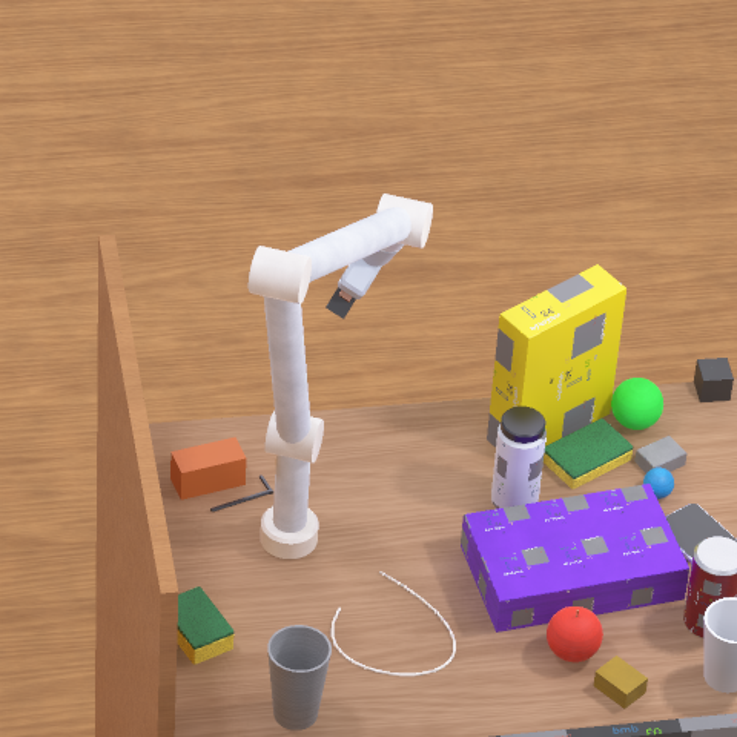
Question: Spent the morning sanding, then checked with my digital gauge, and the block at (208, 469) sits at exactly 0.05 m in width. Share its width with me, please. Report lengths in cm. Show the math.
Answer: Actual span ≈ 5.0 cm, as given
No estimate is needed, so the answer is 5.0 cm.
